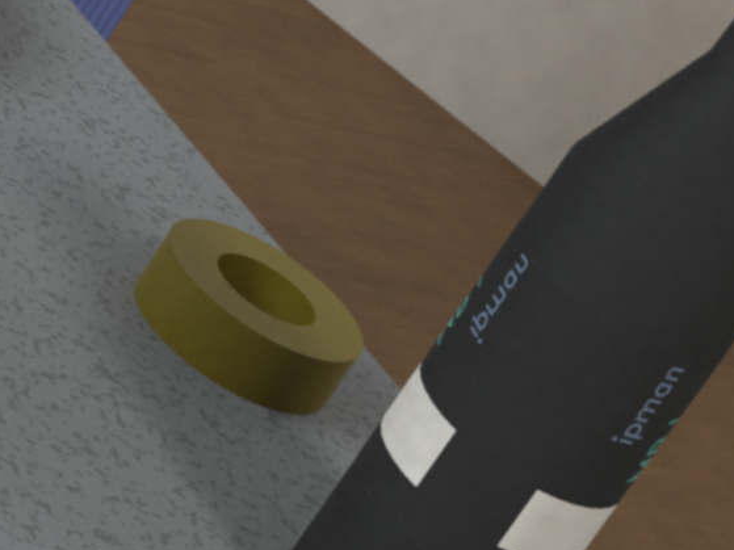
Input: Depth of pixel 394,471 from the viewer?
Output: 1.076 meters
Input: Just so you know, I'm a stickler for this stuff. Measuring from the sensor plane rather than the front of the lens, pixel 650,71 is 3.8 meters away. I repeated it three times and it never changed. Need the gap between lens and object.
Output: 3.8 meters
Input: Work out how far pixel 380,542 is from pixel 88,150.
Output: 0.22 meters
